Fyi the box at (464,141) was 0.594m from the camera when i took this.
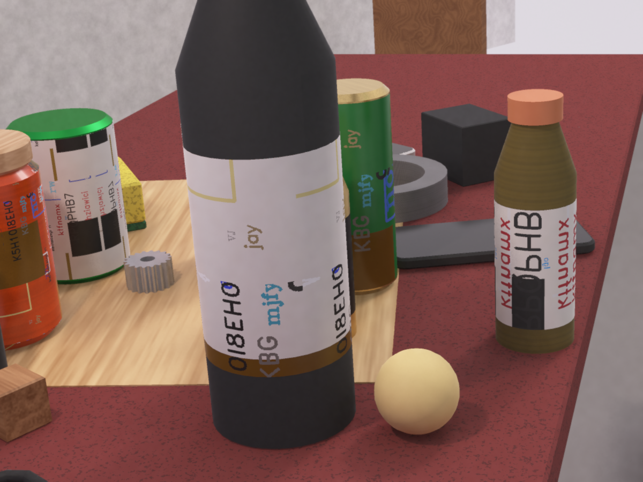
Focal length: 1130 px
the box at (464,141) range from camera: 0.594m
